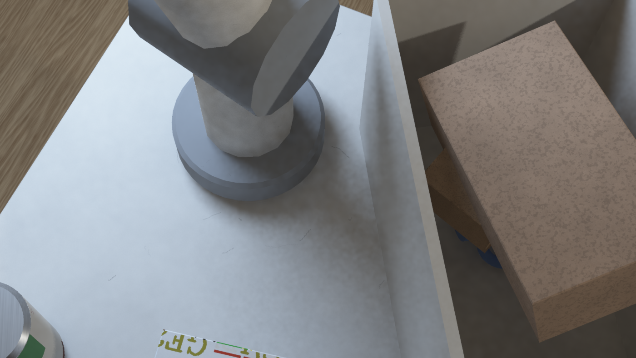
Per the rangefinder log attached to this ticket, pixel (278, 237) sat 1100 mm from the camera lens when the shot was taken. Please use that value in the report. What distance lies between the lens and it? 1100 mm
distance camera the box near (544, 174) About 790 mm
